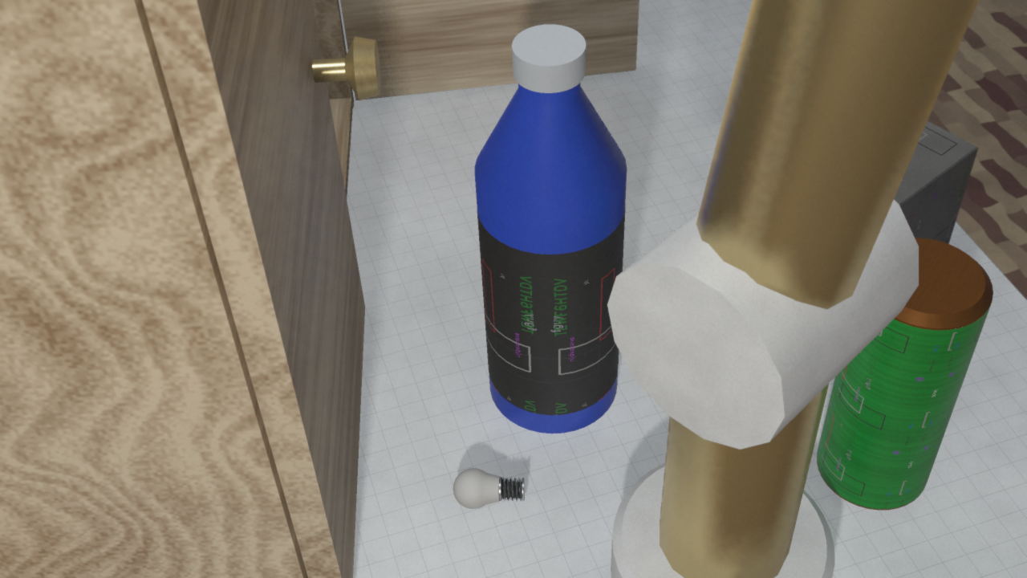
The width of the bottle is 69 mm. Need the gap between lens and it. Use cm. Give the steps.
Actual size: about 6.9 cm (as stated)
Edge pixels: (478, 226), (623, 231)
Size in the image = sqrt((623 - 478)^2 + (231 - 226)^2) = 145 px
Focal length: about 1190 px
Depth = focal length * actual size / size in the image = 1190 * 6.9 / 145 = 56.6 cm
